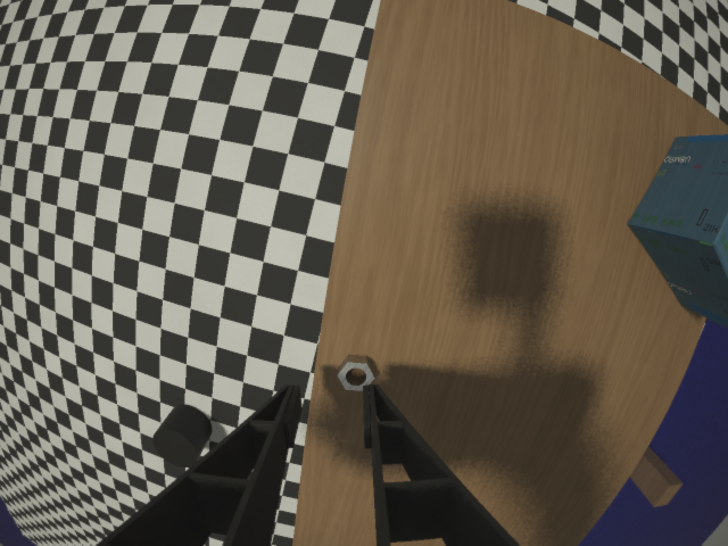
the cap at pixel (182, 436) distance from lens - 0.13 meters.
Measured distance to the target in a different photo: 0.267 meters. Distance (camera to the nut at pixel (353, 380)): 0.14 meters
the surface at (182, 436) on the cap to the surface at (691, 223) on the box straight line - 0.218 meters.
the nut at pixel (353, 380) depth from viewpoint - 0.14 meters.
